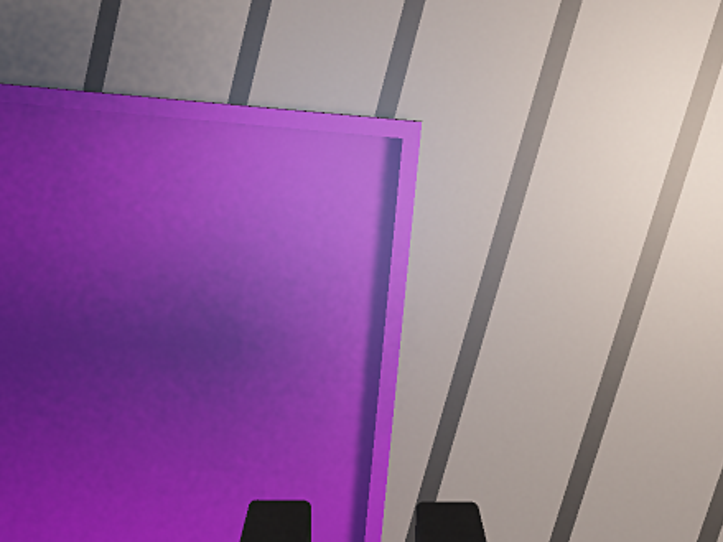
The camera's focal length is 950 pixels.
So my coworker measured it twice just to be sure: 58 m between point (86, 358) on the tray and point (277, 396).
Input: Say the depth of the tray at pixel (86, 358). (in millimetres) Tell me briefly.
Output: About 283 mm from the camera.
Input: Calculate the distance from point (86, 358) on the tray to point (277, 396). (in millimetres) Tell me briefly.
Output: 58 m can't be right. It looks like about 58 mm.
